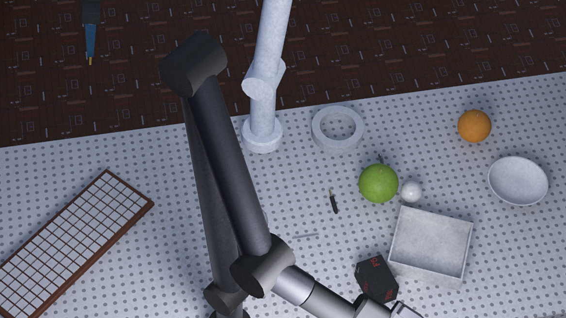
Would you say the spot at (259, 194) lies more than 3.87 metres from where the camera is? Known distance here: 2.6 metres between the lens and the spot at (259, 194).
no
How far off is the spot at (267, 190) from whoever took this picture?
2.61 metres
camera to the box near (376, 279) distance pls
2.39 metres
